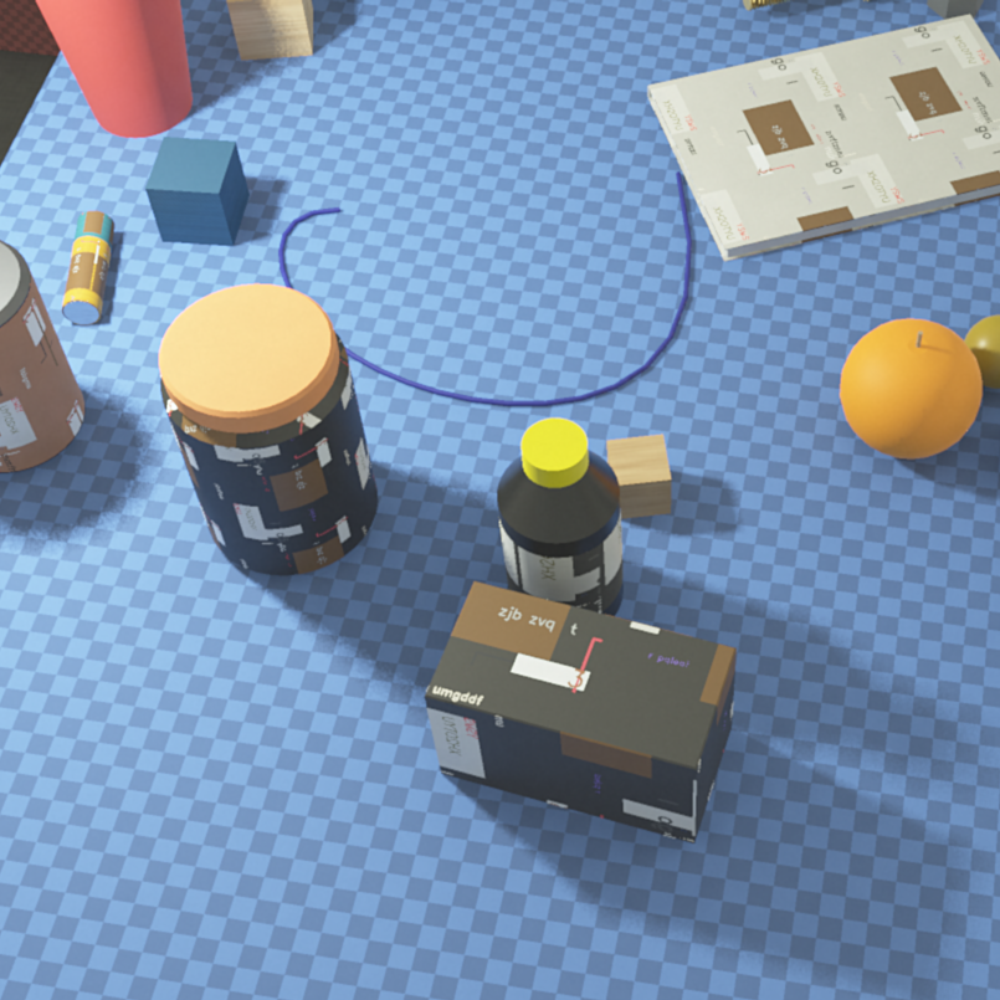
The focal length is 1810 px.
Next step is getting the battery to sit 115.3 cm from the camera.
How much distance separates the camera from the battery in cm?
101.9 cm
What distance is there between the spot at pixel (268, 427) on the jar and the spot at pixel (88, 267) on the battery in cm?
26 cm
